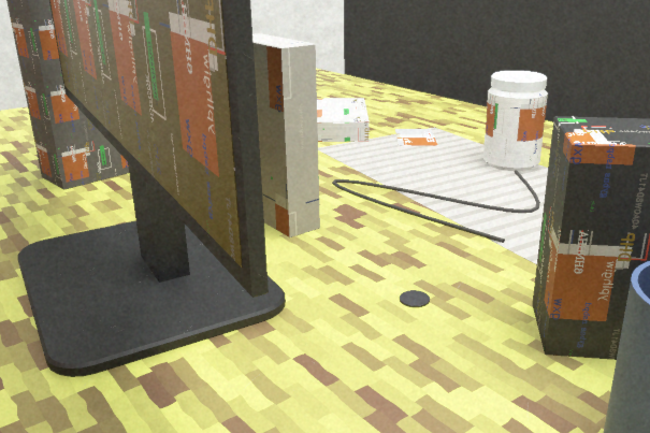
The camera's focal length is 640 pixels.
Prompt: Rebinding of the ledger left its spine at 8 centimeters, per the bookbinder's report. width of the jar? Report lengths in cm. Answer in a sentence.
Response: Edge to edge, the jar spans 6.7 centimeters.

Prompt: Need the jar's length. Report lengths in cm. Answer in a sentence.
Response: The true length of the jar, not its pixel size, is 11.8 centimeters.

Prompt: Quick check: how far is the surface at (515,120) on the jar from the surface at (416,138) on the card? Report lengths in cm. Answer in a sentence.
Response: The vector from the surface at (515,120) on the jar to the surface at (416,138) on the card has a length of 19 centimeters.

